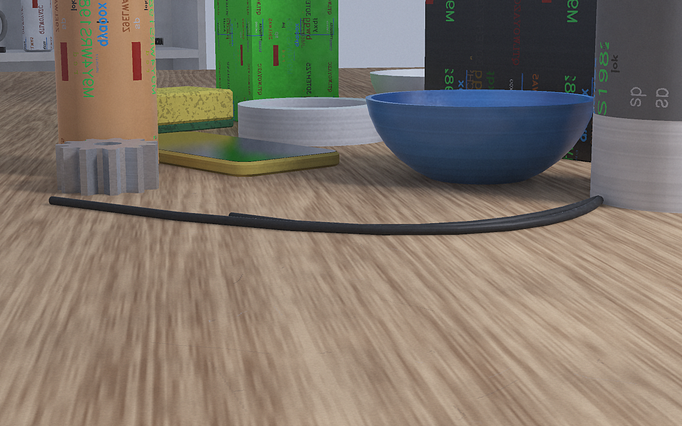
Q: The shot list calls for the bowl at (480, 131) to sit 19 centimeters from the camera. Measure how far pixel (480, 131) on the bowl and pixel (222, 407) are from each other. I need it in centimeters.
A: roughly 30.9 cm
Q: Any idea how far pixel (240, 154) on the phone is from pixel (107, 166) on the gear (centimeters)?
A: Somewhere around 10.5 cm.
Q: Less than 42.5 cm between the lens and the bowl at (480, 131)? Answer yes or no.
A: no
